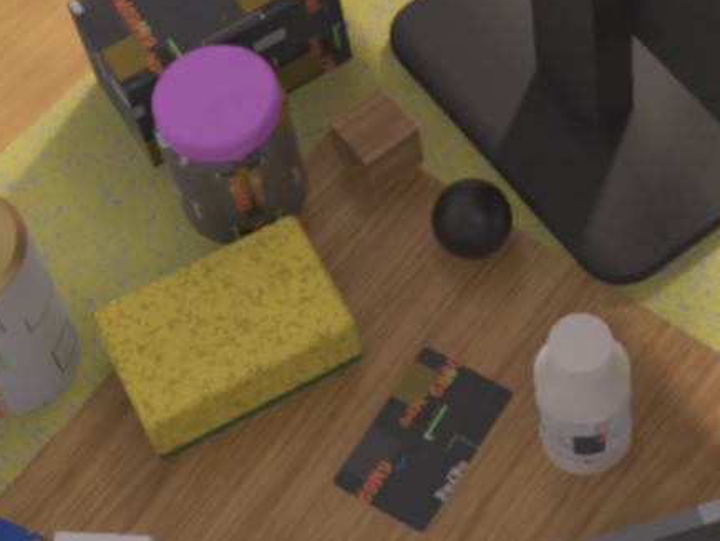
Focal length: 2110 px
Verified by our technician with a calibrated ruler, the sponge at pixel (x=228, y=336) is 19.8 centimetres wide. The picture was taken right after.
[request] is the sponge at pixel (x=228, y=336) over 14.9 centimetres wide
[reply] Yes.
